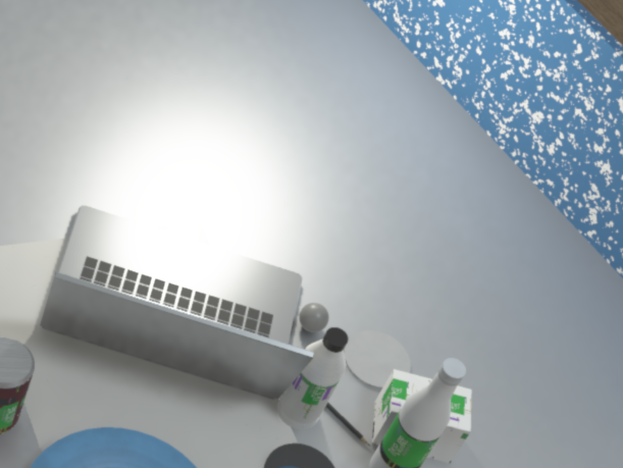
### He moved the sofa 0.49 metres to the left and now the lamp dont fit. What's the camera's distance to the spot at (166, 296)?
2.3 metres

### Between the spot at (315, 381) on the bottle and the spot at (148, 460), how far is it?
0.2 metres

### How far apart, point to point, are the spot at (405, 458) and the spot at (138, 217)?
0.5 metres

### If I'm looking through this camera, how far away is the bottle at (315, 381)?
2.2 metres

